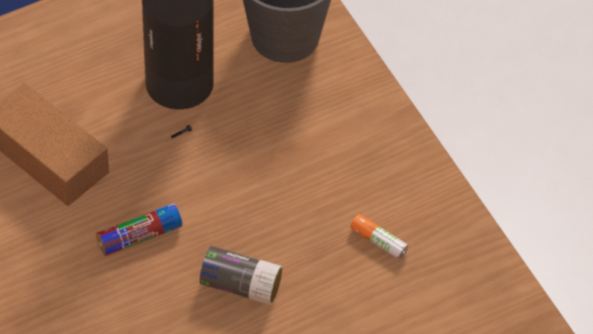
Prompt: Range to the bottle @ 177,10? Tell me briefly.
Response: 2 m or so.

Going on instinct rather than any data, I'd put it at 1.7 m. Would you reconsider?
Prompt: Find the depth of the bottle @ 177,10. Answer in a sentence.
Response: I'd estimate 2 m.

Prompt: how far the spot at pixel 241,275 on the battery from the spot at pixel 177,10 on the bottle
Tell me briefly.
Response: Straight line: 0.2 m.

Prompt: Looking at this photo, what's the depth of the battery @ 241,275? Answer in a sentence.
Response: It's about 2 m away.

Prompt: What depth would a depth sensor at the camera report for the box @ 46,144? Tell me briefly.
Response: Approximately 2 m.

